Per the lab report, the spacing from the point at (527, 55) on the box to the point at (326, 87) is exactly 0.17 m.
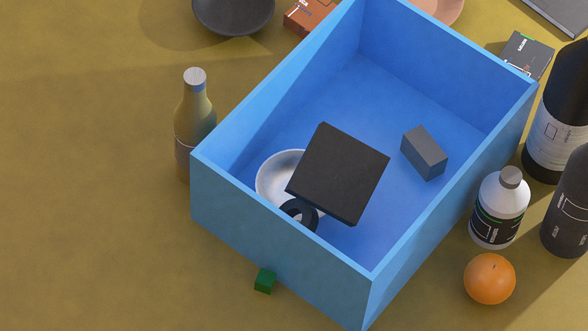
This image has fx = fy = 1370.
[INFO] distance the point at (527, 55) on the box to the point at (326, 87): 0.17 m
